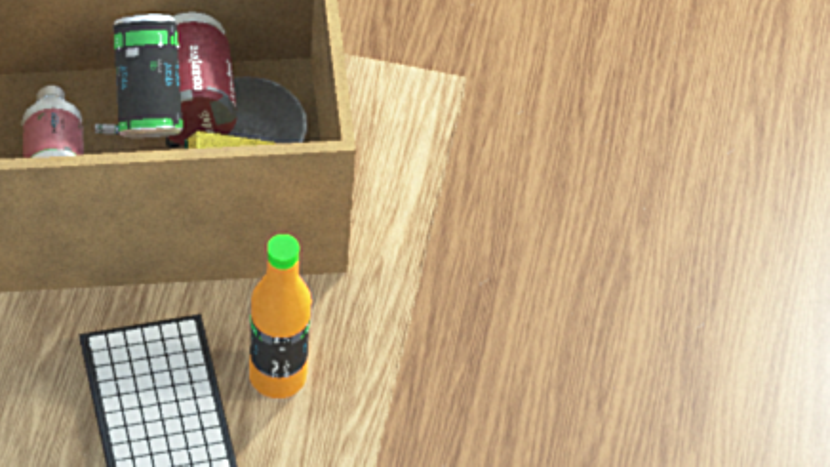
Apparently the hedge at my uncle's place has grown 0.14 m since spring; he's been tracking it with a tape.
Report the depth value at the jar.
approximately 3.54 m
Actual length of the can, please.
approximately 0.12 m
